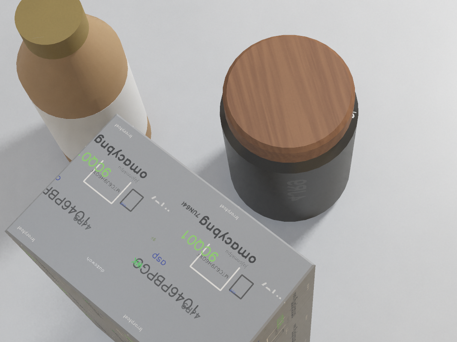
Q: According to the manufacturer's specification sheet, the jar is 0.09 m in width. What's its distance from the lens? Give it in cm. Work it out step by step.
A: Actual size: about 9.0 cm (your figure)
Edge pixels: (224, 139), (358, 115)
Size in pixels = sqrt((358 - 224)^2 + (139 - 115)^2) = 136 px
Focal length: about 900 px
Depth = focal length * actual size / size in pixels = 900 * 9.0 / 136 = 59.6 cm
